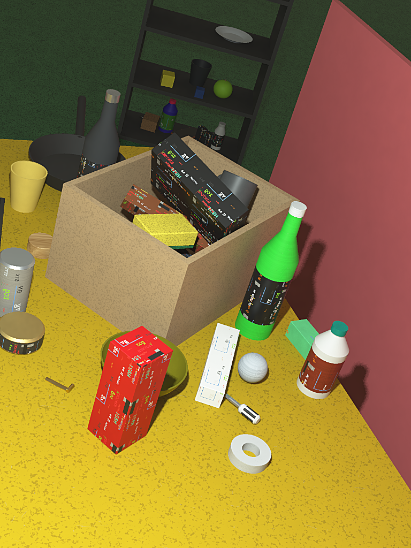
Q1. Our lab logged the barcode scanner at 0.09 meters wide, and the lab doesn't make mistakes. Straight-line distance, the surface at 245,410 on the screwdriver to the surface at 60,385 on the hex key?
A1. 0.33 meters

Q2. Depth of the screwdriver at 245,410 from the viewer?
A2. 1.57 meters

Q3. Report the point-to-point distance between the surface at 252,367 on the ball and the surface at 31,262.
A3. 0.45 meters

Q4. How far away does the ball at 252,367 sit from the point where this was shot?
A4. 1.63 meters

